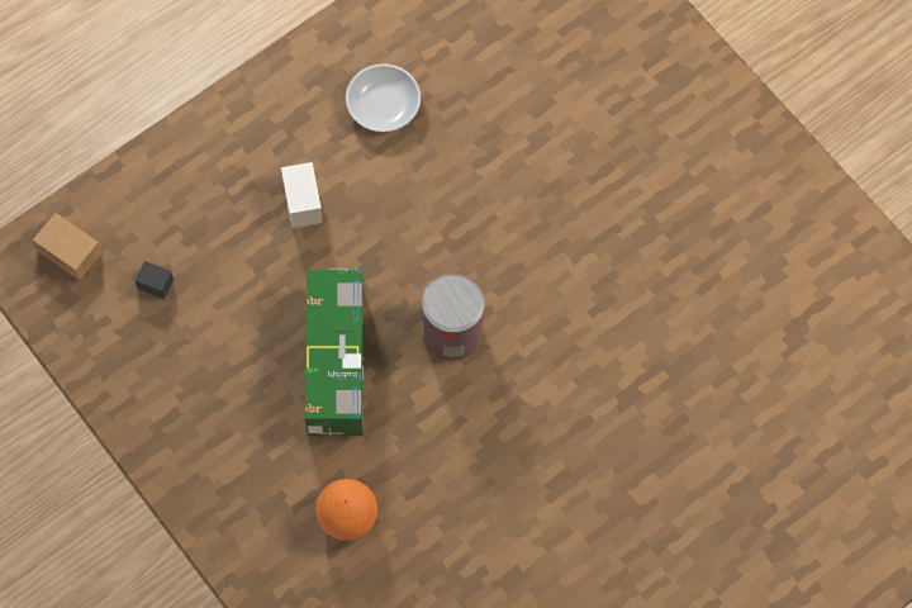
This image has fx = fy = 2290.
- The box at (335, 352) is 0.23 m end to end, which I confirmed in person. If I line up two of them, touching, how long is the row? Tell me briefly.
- Going by the figure you gave, it's 0.46 m.
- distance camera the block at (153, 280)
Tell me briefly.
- The block at (153, 280) has a depth from the camera of 3.24 m.
